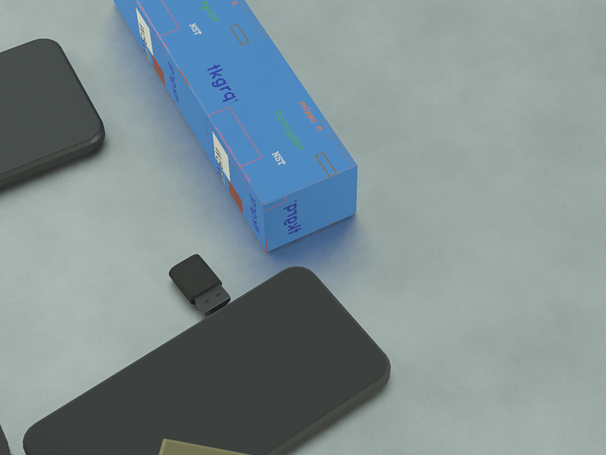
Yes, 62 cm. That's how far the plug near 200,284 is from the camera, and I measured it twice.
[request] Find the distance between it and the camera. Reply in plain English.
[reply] The camera is 62 cm from the plug near 200,284.
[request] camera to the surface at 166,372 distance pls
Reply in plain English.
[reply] It's 59.5 cm away.
